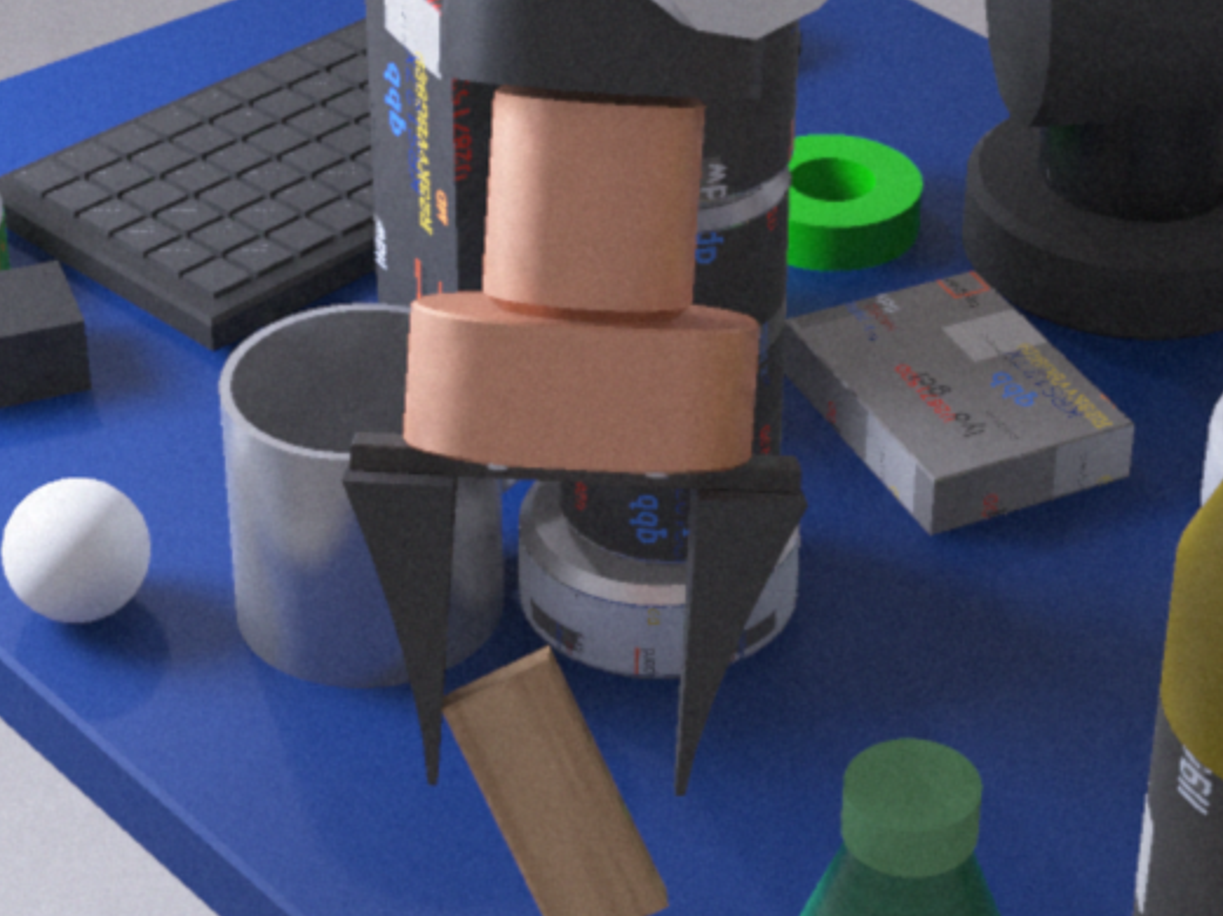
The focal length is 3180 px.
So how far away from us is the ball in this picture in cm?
93.2 centimetres.
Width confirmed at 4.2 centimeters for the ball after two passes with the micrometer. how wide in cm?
4.2 centimetres.
